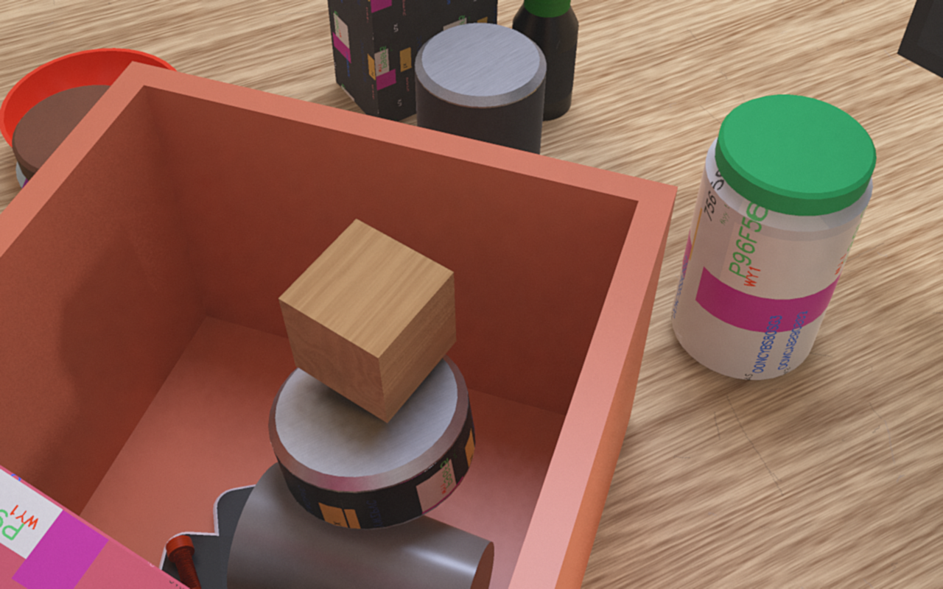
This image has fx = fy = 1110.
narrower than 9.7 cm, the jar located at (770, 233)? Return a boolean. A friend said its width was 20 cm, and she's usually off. true
